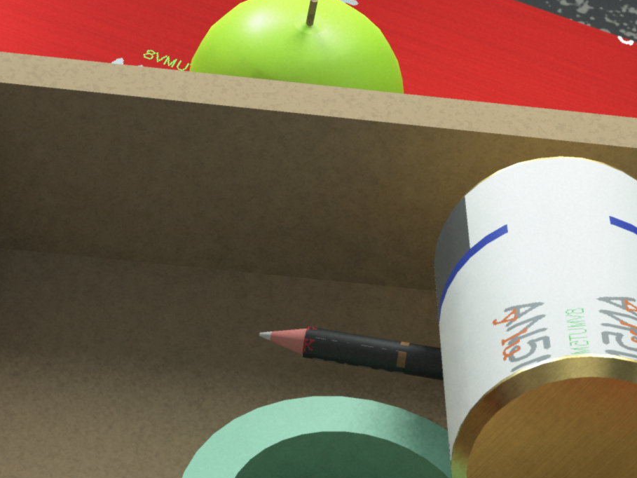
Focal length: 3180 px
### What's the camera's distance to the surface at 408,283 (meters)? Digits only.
1.036

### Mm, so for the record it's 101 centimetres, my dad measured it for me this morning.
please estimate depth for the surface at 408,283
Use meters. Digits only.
1.01

